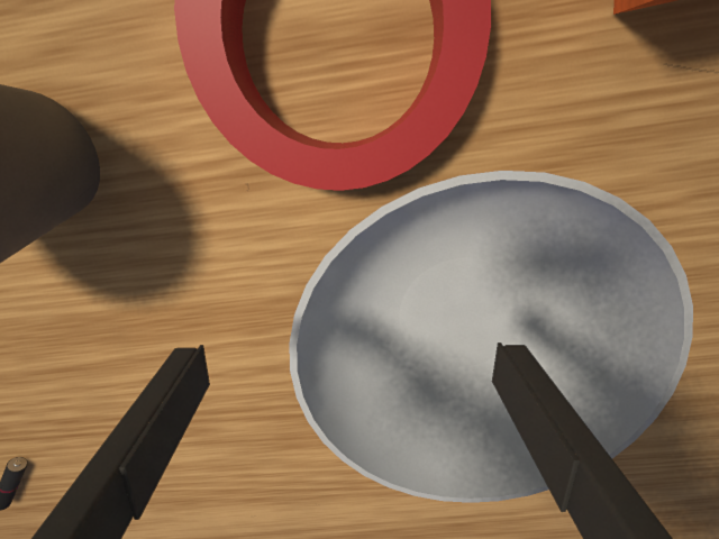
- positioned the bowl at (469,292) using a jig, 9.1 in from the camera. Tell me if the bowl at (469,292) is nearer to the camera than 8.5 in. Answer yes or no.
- no
